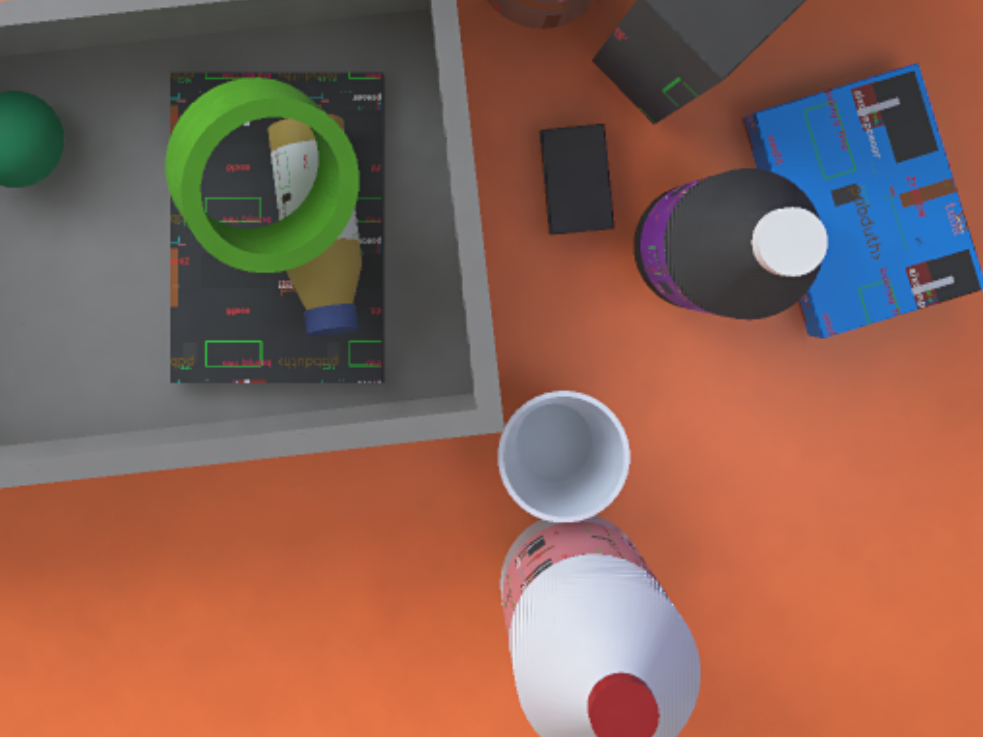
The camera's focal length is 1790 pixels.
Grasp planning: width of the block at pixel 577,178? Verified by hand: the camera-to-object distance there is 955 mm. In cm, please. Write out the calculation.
Depth = 95.5 cm (from the question)
Edge pixels: (544, 182), (607, 176)
Size in the image = √((607 - 544)² + (182 - 176)²) = 63 px
True size = depth × size in the image / focal length = 95.5 × 63 / 1790 = 3.4 cm
